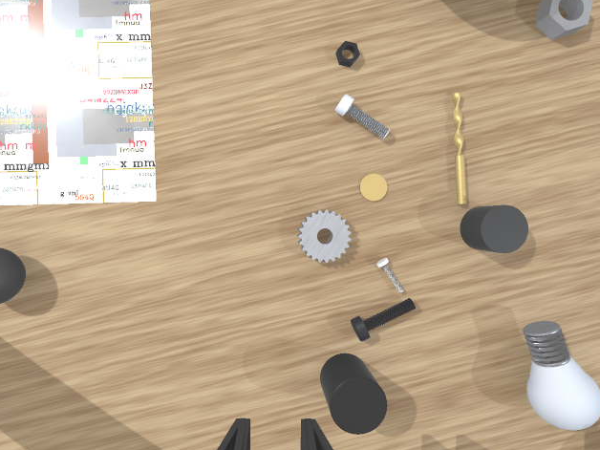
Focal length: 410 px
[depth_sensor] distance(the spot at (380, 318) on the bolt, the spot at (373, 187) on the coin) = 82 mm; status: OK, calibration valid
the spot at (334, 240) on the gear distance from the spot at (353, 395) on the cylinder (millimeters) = 88
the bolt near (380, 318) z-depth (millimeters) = 254
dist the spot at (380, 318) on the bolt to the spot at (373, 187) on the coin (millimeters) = 82
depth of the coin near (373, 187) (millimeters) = 261
